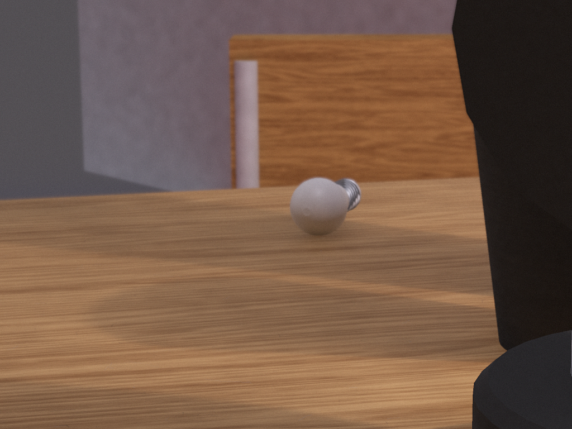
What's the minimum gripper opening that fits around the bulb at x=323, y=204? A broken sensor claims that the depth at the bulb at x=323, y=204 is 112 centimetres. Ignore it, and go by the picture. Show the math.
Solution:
Distance ≈ 74.5 cm
Edges: (325, 179), (325, 234)
Apparent size = 234 − 179 = 55 px
Focal length ≈ 1510 px
Physical size = distance × apparent size / focal length = 74.5 × 55 / 1510 = 2.7 cm
